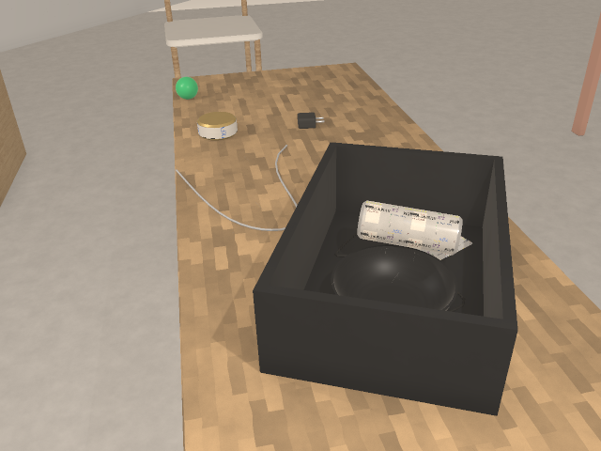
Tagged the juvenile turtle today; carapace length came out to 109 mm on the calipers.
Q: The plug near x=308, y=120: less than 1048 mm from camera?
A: no
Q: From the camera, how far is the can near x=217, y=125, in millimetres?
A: 1189 mm
